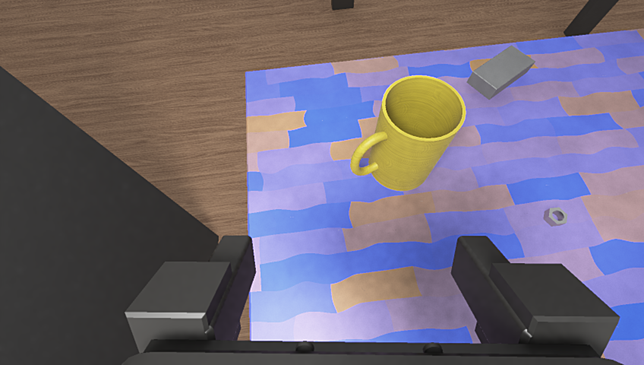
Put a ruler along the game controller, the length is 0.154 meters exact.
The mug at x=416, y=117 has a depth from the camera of 0.357 meters.
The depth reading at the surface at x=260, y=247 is 0.347 meters.
